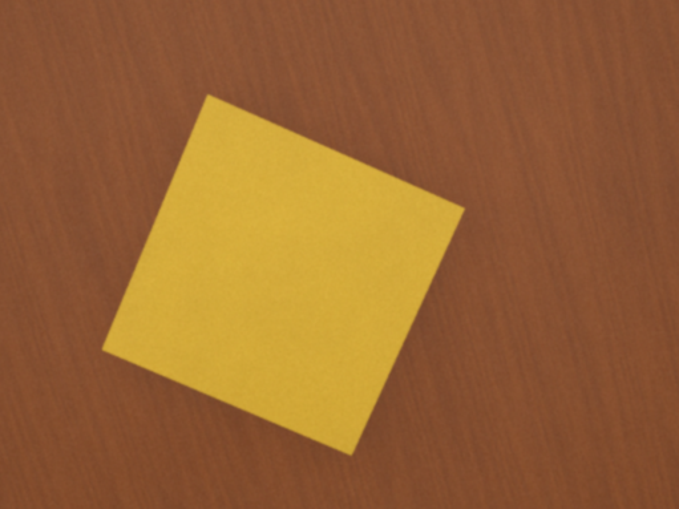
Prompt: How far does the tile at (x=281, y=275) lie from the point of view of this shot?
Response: 21.7 cm

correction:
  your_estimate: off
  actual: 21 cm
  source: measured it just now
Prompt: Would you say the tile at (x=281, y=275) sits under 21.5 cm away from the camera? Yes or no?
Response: Yes

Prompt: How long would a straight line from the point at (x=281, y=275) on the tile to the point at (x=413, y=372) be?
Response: 5.6 cm

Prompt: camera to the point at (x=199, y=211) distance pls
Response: 20.7 cm

